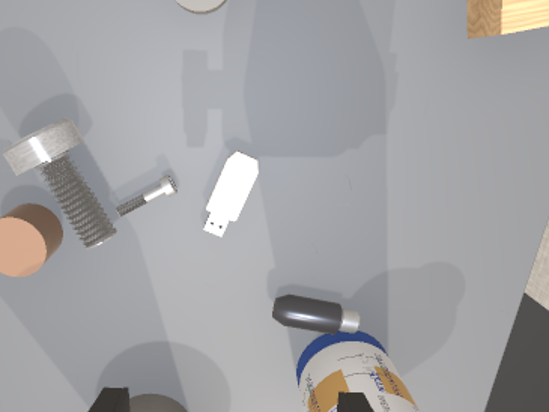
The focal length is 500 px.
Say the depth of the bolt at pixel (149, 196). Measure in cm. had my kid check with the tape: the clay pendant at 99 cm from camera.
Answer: 27.3 centimeters
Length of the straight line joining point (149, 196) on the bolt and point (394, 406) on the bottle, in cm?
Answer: 16.9 centimeters
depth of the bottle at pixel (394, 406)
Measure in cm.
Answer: 24.2 centimeters
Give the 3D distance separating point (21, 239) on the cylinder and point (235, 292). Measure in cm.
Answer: 12.4 centimeters
